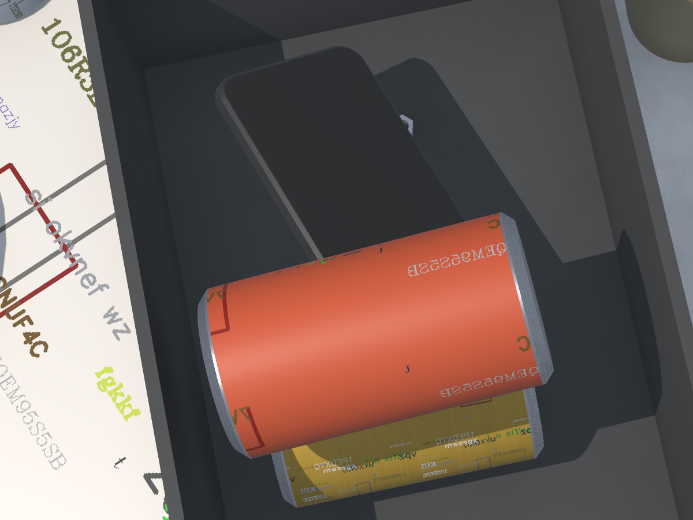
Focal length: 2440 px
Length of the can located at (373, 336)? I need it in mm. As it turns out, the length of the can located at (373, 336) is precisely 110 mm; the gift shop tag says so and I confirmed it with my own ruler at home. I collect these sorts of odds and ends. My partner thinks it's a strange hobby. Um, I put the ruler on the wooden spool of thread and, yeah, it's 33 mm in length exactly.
Based on your figure, 110 mm.
